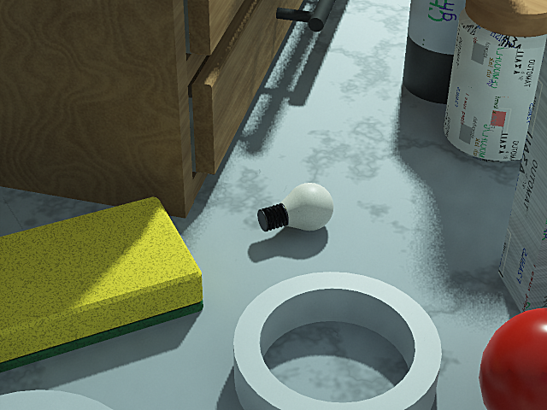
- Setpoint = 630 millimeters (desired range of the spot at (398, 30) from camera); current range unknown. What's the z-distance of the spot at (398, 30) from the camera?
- 776 millimeters
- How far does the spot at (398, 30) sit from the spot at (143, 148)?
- 293 millimeters
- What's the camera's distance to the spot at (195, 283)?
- 514 millimeters
